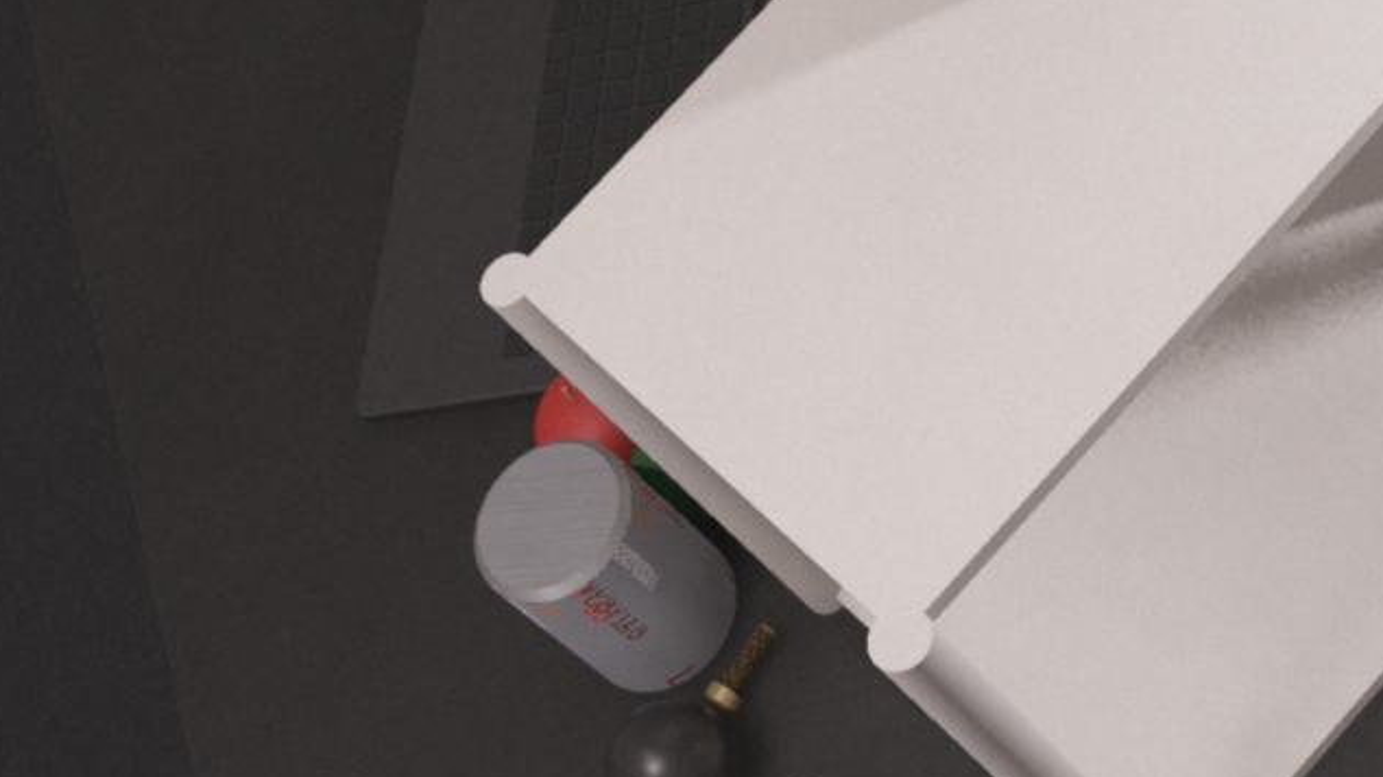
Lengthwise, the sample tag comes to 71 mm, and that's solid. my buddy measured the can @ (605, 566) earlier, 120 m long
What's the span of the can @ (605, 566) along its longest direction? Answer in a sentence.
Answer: It looks closer to 124 mm, so I'd double-check that 120 m.
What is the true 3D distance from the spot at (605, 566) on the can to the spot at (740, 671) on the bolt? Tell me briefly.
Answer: roughly 97 mm
